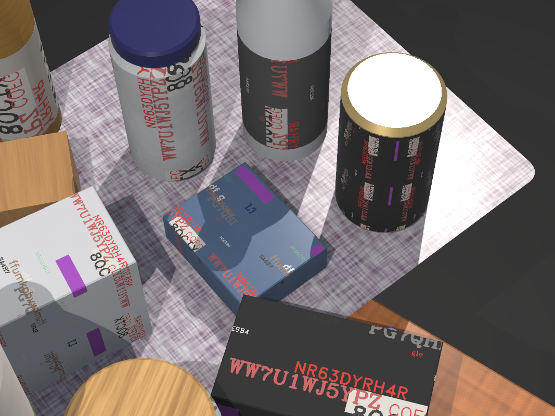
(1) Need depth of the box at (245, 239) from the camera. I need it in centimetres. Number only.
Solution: 77
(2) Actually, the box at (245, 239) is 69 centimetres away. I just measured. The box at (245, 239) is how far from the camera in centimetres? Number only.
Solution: 69
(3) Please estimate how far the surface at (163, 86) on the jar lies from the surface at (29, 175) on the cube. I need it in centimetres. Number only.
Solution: 10.1
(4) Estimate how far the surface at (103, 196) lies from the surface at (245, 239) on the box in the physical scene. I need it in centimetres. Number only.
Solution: 10.6
